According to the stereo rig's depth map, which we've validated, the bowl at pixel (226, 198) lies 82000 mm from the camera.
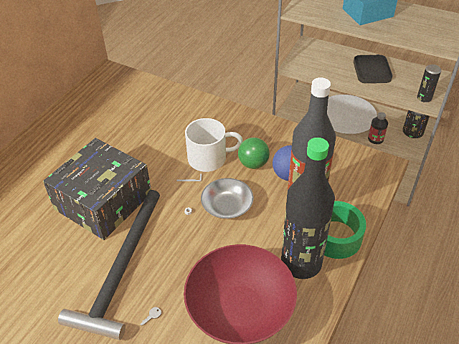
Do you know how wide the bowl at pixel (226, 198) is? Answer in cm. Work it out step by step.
82000 mm can't be right, so I'll go by the picture.
Depth ≈ 109.5 cm
Edge pixels: (201, 198), (252, 198)
Size in the image = 252 - 201 = 51 px
Focal length ≈ 550 px
Actual size = depth · size in the image / focal length = 109.5 · 51 / 550 = 10.2 cm
